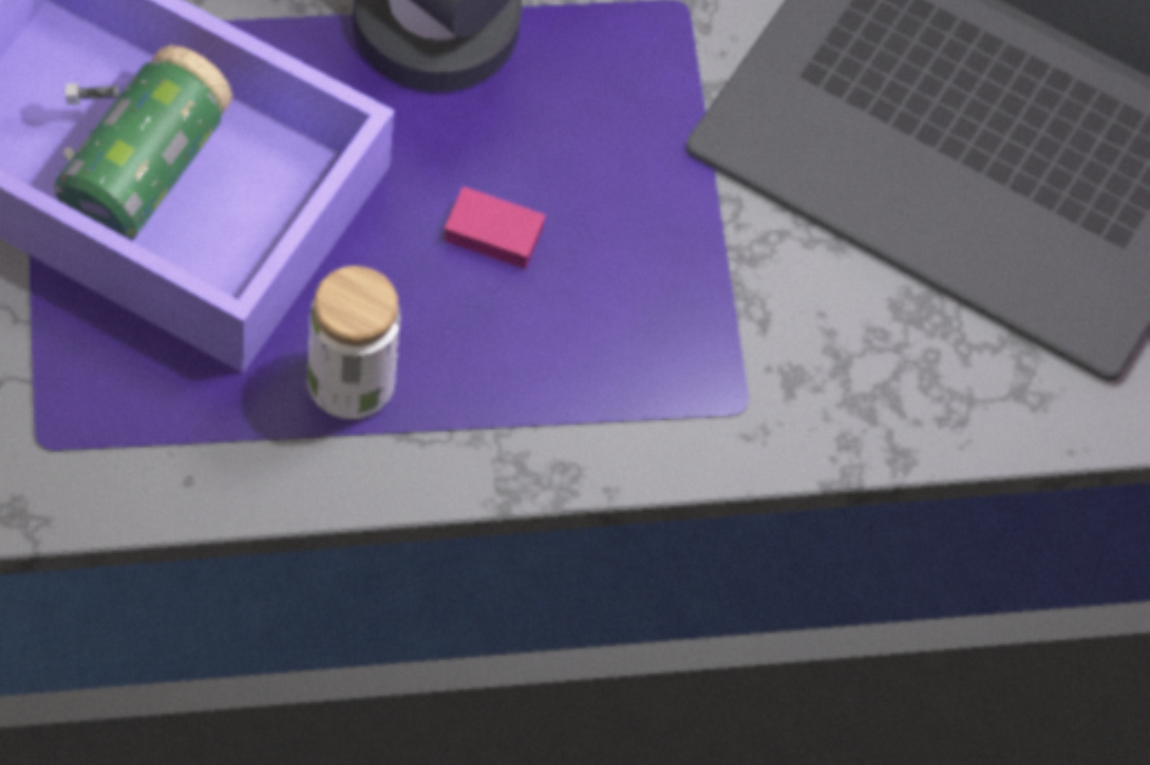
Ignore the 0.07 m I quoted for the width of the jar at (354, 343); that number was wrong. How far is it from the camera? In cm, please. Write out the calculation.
Actual span ≈ 5.9 cm
Endpoints: (309, 342), (397, 342)
Apparent span = 397 − 309 = 88 px
Focal length ≈ 3700 px
Depth = focal length × actual span ÷ apparent span = 3700 × 5.9 ÷ 88 = 248.1 cm
